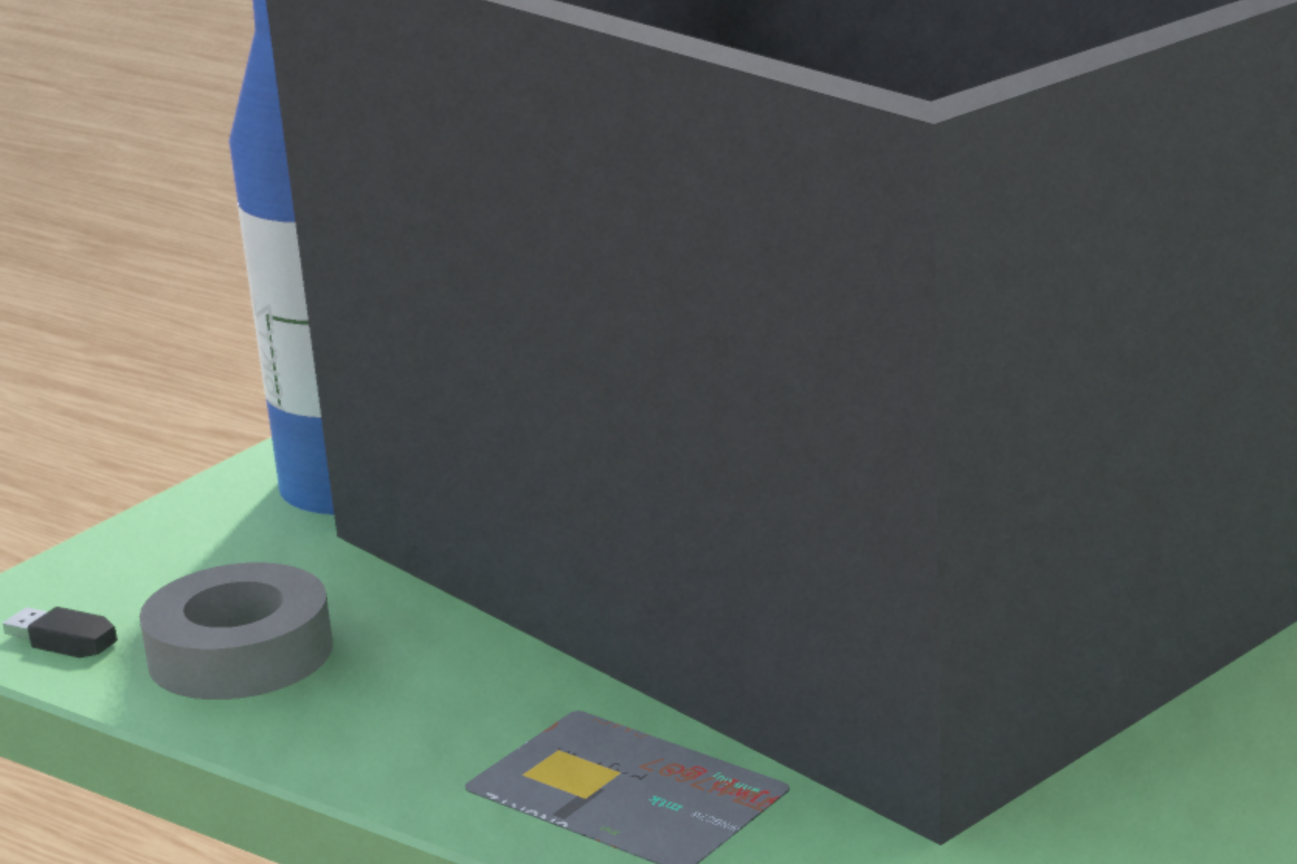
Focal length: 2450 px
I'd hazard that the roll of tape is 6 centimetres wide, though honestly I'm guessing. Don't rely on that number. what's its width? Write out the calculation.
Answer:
Distance ≈ 80.0 cm
Edges: (144, 646), (328, 615)
Apparent size = sqrt((328 - 144)^2 + (646 - 615)^2) = 187 px
Real size = distance * apparent size / focal length = 80.0 * 187 / 2450 = 6.1 cm
